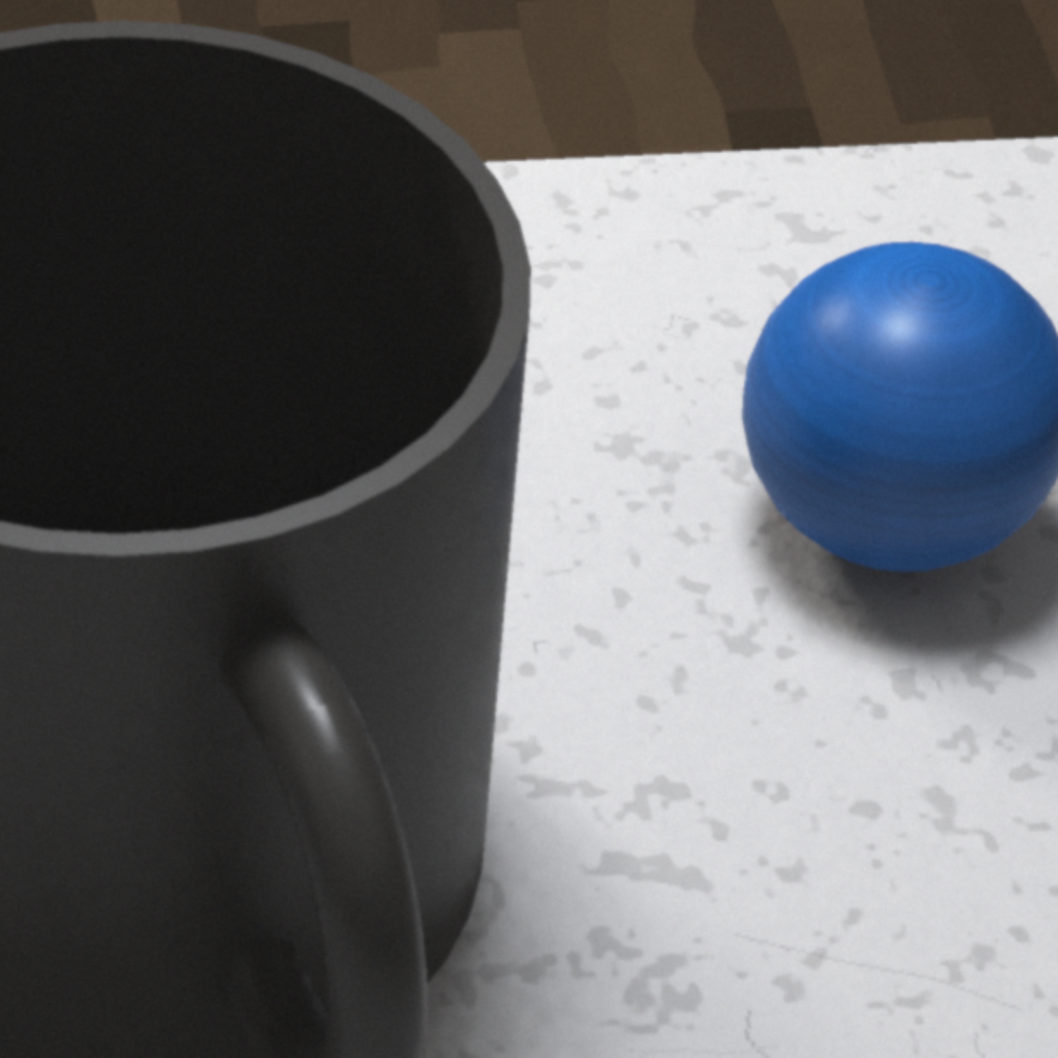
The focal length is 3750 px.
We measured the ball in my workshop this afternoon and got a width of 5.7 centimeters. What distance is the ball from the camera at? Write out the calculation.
Physical span ≈ 5.7 cm (your figure)
Edge pixels: (791, 523), (1025, 289)
Span in the image = √((1025 − 791)² + (523 − 289)²) = 331 px
Depth = focal length × physical span ÷ span in the image = 3750 × 5.7 ÷ 331 = 64.6 cm
